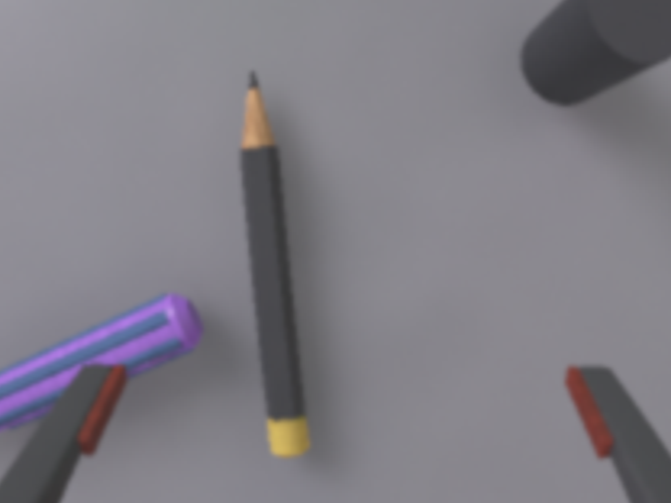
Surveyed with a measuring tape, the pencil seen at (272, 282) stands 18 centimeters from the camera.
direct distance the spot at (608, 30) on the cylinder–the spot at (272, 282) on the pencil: 10 centimeters.
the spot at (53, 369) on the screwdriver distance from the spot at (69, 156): 6 centimeters.
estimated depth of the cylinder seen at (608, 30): 13 centimeters.
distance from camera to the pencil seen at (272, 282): 18 centimeters.
